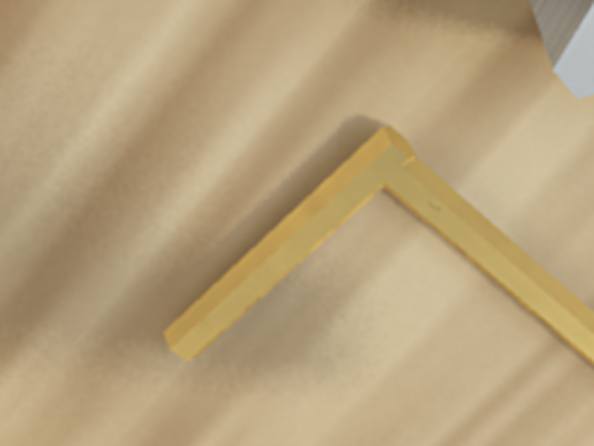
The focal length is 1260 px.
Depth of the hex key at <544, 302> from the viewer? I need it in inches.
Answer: Approx. 4.3 inches.
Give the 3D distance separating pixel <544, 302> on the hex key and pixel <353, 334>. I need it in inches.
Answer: Approx. 0.7 inches.
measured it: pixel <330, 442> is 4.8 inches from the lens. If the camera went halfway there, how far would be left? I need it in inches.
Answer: 2.4 inches.
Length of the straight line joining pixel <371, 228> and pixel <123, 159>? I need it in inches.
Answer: Approx. 0.9 inches.
